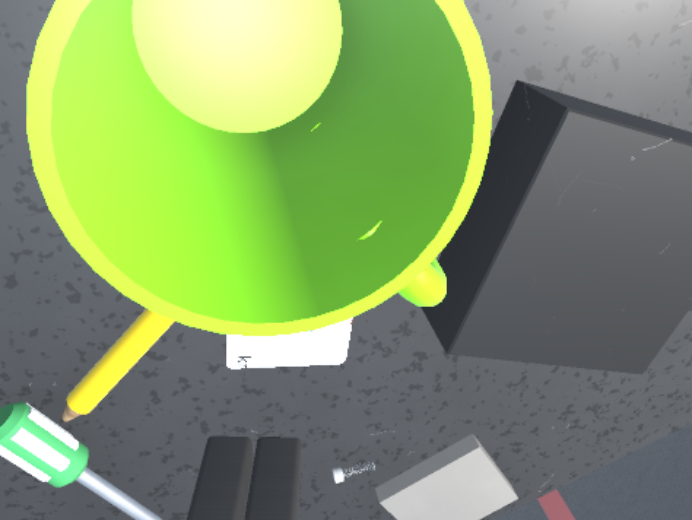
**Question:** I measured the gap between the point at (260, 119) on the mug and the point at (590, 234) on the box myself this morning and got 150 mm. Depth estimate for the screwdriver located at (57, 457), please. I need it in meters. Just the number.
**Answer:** 0.276

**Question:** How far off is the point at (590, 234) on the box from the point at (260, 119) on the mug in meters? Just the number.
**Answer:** 0.15

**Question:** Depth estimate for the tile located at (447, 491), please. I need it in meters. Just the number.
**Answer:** 0.38

